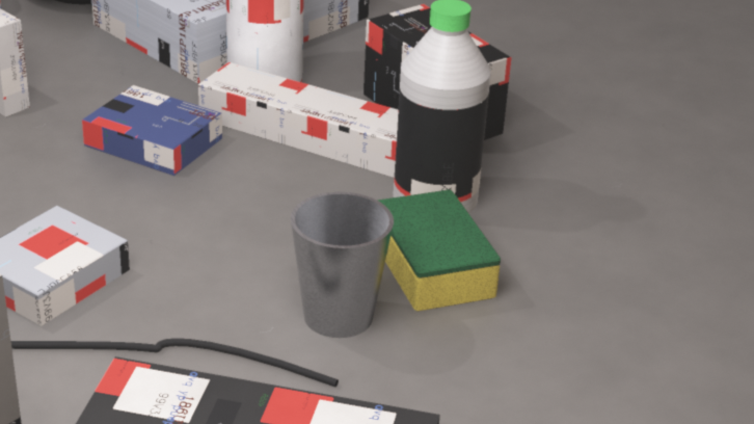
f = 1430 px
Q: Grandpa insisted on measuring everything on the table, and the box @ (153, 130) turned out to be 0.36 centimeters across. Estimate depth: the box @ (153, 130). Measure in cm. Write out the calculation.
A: 0.36 centimeters can't be right, so I'll go by the picture.
Actual size ≈ 10.2 cm
Edge pixels: (93, 111), (208, 147)
Size in the image = √((208 − 93)² + (147 − 111)²) = 121 px
Distance from the camera = focal length × actual size / size in the image = 1430 × 10.2 / 121 = 120.5 cm
